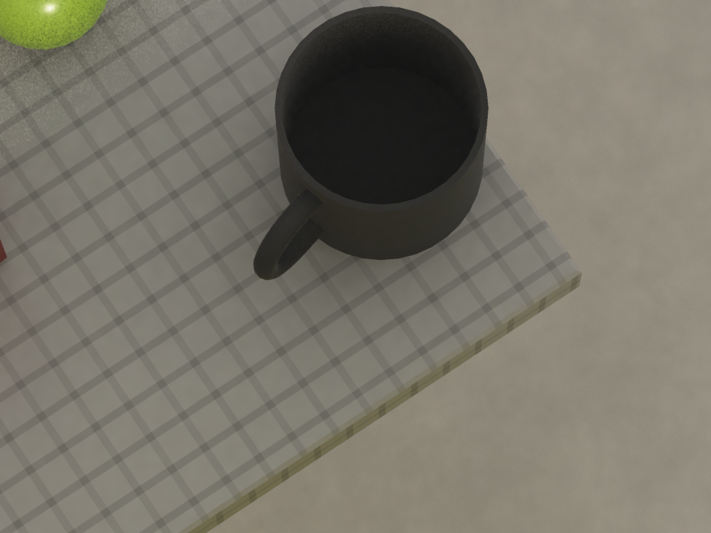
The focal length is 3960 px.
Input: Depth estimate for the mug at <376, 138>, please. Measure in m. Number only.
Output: 1.72
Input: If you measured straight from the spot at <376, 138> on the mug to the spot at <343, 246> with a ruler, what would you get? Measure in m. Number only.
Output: 0.05
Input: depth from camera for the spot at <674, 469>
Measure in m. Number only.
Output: 2.42
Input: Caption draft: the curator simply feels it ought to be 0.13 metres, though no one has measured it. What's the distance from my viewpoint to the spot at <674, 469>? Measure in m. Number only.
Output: 2.42
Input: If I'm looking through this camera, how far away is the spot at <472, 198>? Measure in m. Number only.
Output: 1.7
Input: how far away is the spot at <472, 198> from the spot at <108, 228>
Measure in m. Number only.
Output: 0.16
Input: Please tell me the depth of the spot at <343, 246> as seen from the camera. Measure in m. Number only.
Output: 1.7
